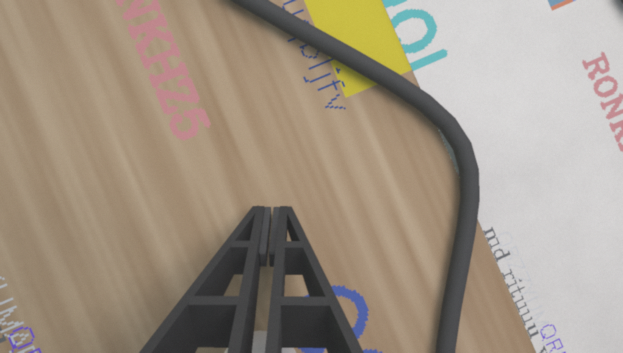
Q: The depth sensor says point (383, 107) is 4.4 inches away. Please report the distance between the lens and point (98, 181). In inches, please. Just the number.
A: 4.2
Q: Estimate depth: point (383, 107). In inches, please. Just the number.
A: 4.4
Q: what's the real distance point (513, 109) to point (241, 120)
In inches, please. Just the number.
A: 3
